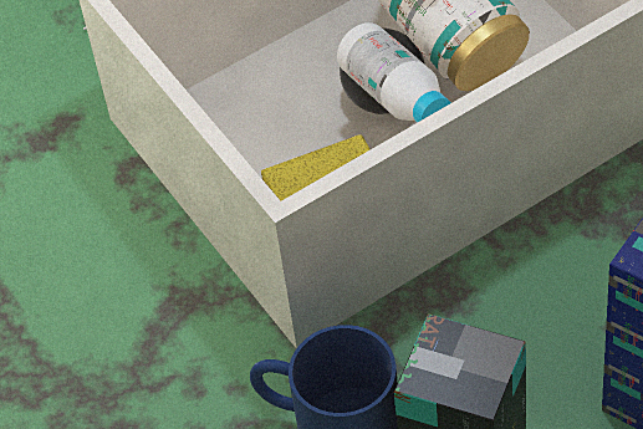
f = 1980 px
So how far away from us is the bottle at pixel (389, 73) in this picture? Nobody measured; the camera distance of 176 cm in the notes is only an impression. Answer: 159 cm
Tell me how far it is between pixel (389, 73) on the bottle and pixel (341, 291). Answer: 18 cm
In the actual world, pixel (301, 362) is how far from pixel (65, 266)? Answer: 26 cm
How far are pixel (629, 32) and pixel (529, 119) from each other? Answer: 11 cm
